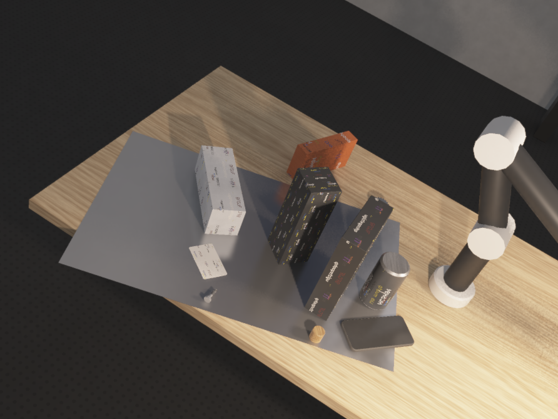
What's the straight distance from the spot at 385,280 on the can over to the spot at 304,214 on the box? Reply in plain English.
That's roughly 0.22 m.

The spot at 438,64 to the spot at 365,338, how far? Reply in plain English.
I'd say 2.76 m.

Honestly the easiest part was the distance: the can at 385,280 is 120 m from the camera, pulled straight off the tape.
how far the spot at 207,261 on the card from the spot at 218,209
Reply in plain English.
About 0.11 m apart.

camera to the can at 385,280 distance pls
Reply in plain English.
I think there's been a mix-up: it looks like 1.37 m, not 120 m.

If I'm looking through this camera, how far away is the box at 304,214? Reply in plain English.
Approximately 1.35 m.

